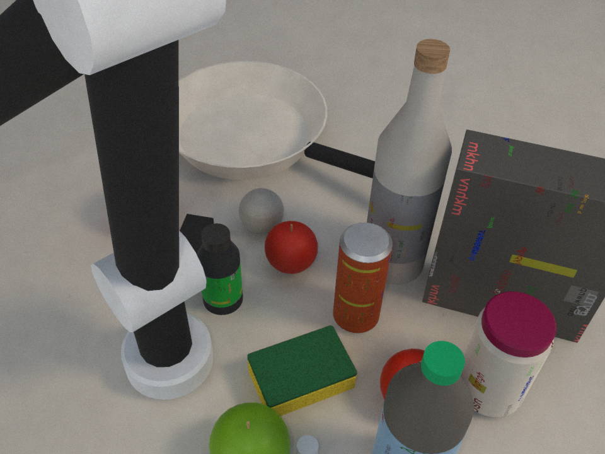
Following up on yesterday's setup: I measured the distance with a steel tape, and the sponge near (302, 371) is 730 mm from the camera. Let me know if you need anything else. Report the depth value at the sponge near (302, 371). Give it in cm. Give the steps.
Distance ≈ 73.0 cm (your figure)
There's nothing to calculate: the depth is 73.0 cm.
